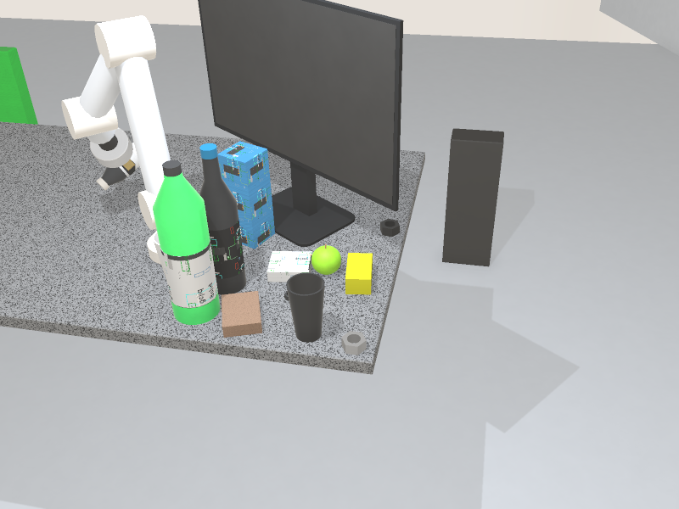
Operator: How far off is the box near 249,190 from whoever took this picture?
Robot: Around 1.45m
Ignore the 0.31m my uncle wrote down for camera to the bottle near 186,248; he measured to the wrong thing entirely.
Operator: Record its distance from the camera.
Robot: Around 1.22m
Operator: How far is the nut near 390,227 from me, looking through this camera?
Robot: Around 1.54m
